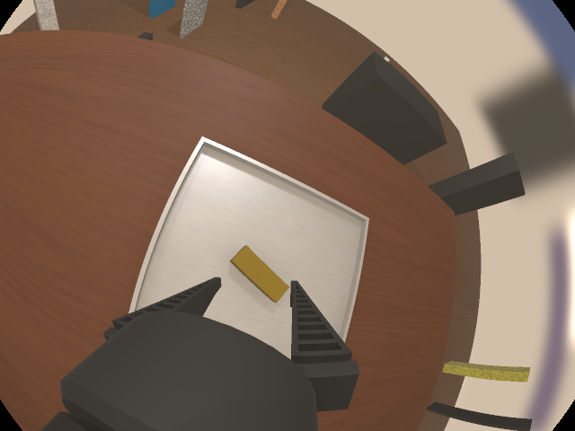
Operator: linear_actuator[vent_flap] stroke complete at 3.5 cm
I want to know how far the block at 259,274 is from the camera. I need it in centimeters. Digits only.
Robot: 19.5
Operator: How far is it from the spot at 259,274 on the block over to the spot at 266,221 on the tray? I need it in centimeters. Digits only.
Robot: 5.7
